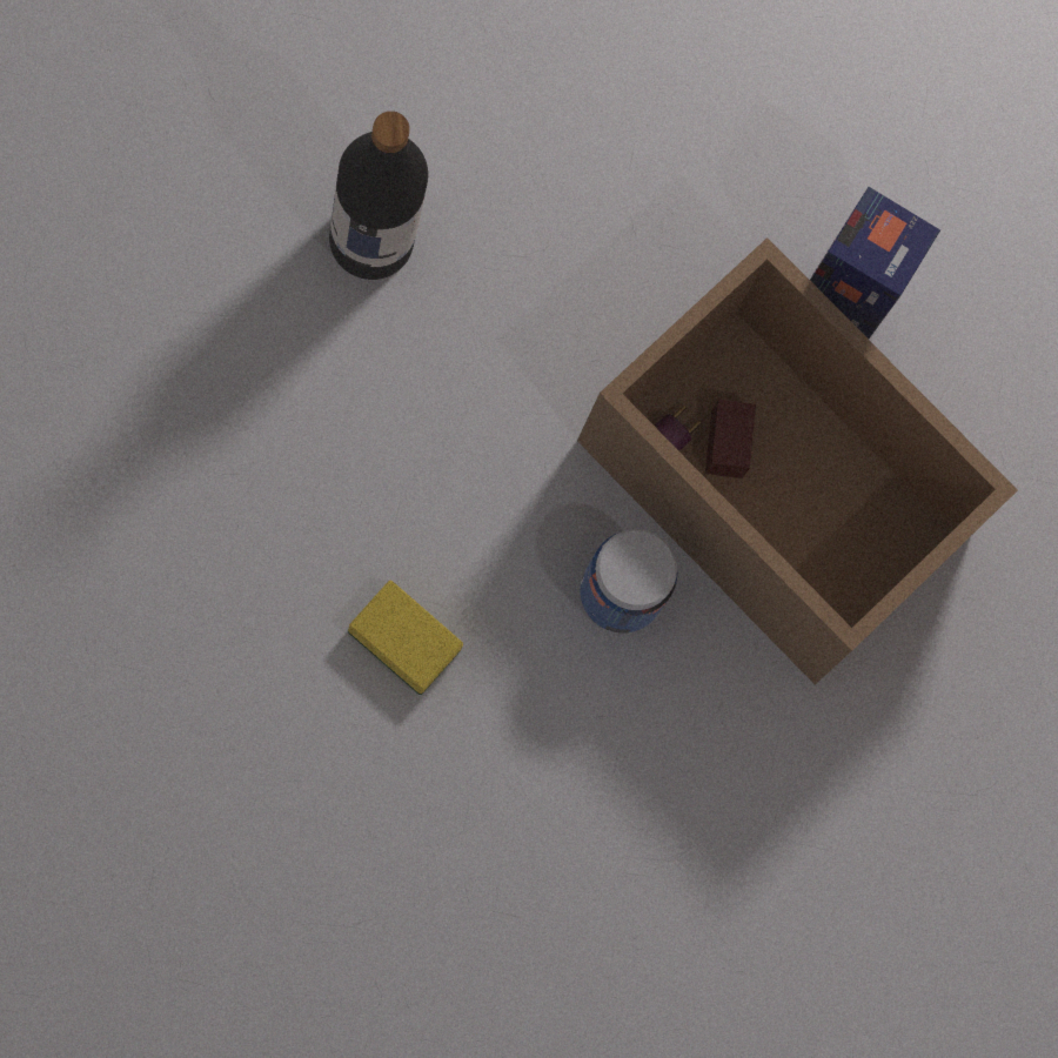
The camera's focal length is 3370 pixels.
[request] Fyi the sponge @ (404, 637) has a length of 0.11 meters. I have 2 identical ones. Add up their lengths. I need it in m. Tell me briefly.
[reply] That would be 0.22 meters.
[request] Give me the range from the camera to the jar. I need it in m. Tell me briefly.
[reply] Depth: 3.67 meters.
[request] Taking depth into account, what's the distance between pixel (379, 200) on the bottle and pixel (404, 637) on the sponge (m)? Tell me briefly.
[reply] It comes to 0.49 meters.
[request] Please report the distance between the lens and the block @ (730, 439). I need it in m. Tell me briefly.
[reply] The camera is 3.8 meters from the block @ (730, 439).
